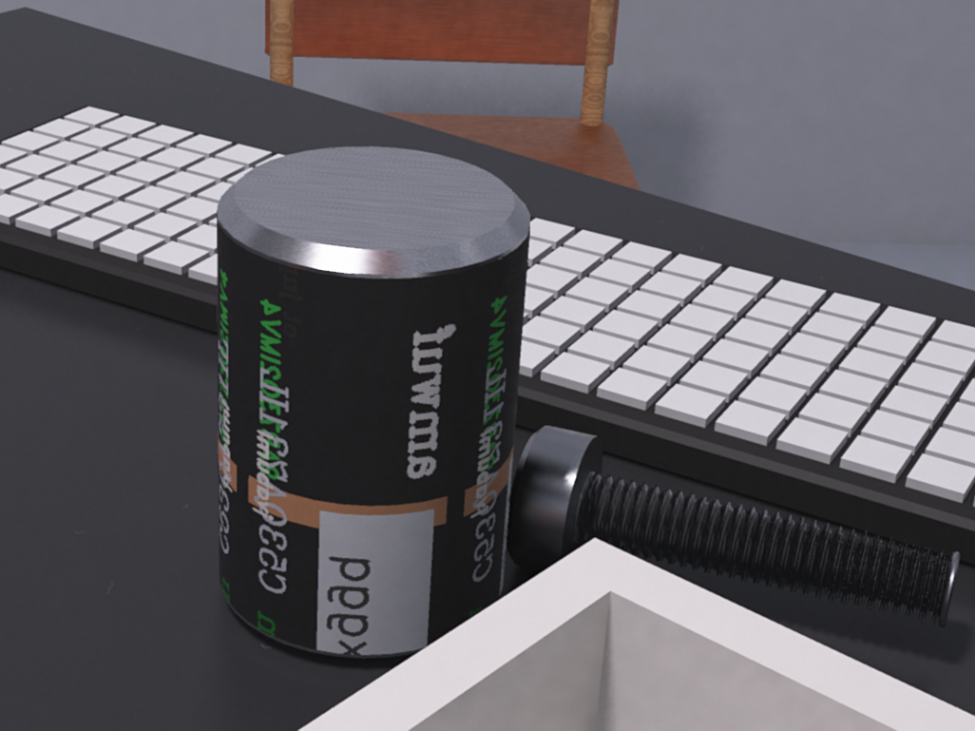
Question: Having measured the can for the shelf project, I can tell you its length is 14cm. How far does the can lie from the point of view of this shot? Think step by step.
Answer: Real size ≈ 14.0 cm, as given
Edges: (373, 146), (373, 661)
Apparent size = 661 − 146 = 515 px
Focal length ≈ 1800 px
Distance = focal length × real size / apparent size = 1800 × 14.0 / 515 = 48.9 cm
